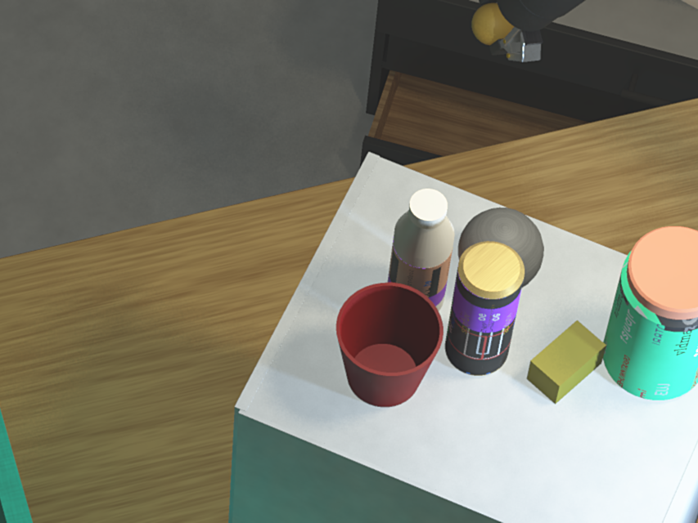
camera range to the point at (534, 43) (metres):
3.11
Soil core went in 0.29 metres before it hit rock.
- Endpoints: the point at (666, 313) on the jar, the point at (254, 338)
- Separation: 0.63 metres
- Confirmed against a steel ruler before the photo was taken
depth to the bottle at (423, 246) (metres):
2.31
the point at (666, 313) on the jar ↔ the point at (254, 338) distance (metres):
0.63
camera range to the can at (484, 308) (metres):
2.29
